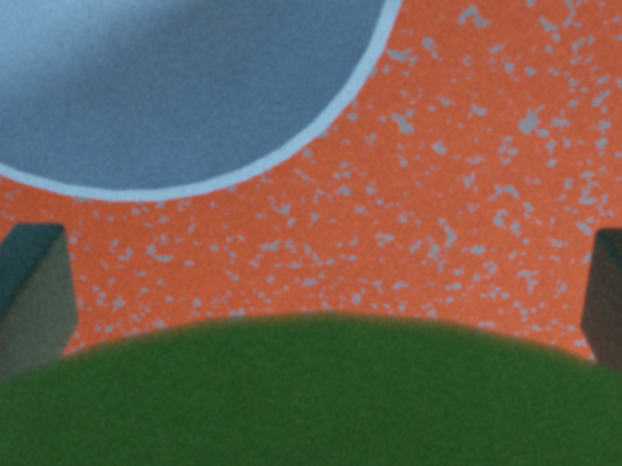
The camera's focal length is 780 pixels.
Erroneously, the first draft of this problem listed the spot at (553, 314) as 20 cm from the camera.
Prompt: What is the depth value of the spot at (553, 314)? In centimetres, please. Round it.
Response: 26

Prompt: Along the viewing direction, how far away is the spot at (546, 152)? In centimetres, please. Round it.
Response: 22

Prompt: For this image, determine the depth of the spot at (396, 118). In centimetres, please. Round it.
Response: 22

